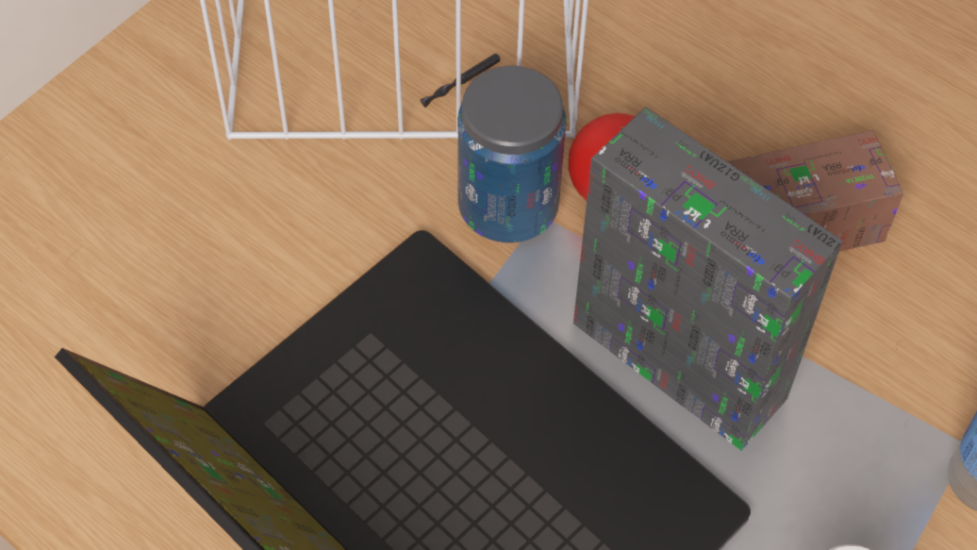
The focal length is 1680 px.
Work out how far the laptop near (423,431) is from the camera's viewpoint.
Approximately 126.9 cm
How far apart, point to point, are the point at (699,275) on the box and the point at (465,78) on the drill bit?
Approximately 39.2 cm
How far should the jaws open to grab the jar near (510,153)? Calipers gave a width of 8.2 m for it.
Roughly 8.2 cm. The 8.2 m figure must have the wrong number or unit.
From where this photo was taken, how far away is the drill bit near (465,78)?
Approximately 146.9 cm
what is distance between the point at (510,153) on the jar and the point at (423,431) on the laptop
Approximately 22 cm
